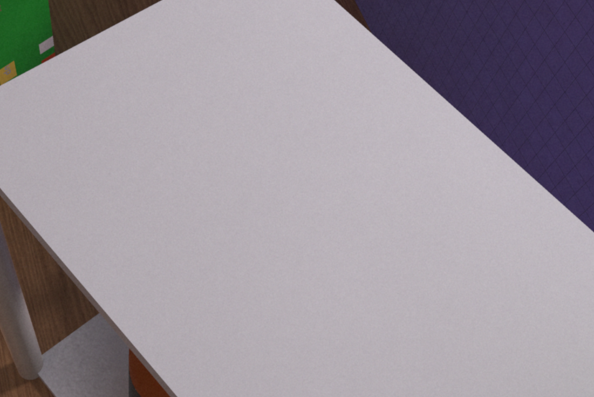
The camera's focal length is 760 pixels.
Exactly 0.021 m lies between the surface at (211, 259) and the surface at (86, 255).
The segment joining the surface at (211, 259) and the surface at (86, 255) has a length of 0.021 m.
